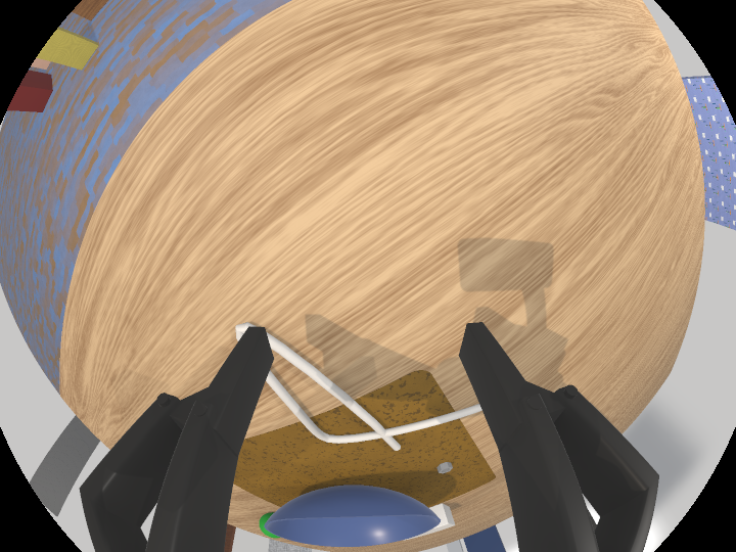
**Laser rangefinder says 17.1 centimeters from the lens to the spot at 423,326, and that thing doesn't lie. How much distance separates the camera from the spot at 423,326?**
17.1 centimeters

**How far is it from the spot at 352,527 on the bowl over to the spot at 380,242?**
~46.9 centimeters

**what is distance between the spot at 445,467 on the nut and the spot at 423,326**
~22.8 centimeters

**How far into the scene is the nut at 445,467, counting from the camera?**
~23.9 centimeters

